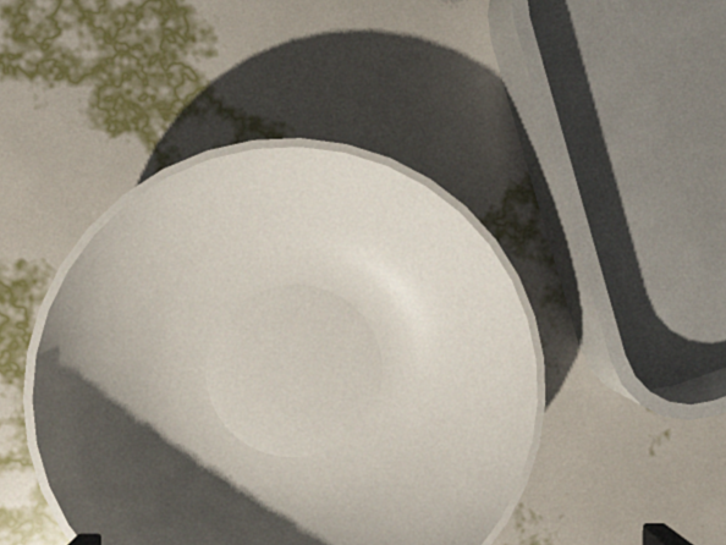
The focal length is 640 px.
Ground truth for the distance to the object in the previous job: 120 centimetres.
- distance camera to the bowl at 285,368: 27.2 centimetres.
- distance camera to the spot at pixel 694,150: 28.3 centimetres.
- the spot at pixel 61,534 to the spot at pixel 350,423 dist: 13.2 centimetres.
